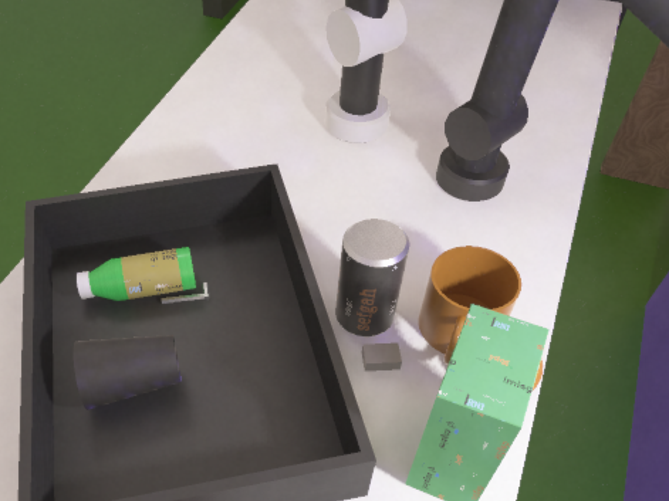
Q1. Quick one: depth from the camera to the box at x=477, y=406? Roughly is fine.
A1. About 49 centimetres

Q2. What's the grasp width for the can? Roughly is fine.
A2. About 6 centimetres

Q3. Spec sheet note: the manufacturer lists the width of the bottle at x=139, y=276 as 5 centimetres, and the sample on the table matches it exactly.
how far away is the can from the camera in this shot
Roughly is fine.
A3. About 70 centimetres

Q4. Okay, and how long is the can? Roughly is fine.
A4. About 14 centimetres

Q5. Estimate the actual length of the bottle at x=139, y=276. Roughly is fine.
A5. About 14 centimetres

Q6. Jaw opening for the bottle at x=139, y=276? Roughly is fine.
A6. 5 centimetres

